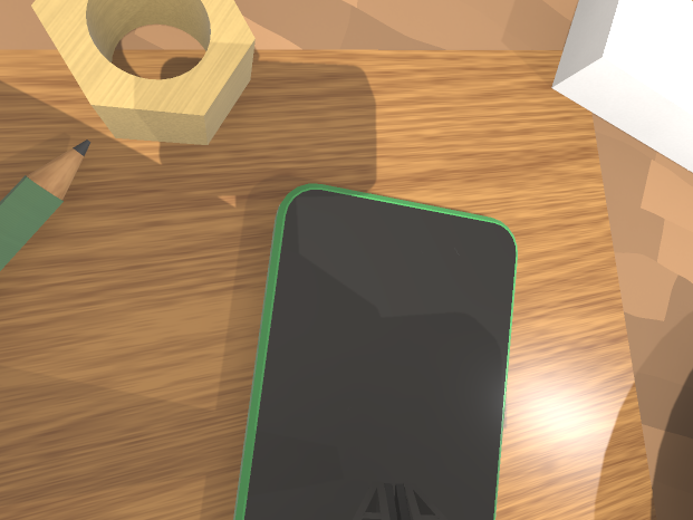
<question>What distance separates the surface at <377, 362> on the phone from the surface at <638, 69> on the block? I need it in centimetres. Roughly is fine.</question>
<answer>12</answer>
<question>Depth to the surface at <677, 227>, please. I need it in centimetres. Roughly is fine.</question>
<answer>16</answer>
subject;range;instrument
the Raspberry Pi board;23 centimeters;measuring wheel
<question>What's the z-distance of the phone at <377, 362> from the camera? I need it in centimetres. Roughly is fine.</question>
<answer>11</answer>
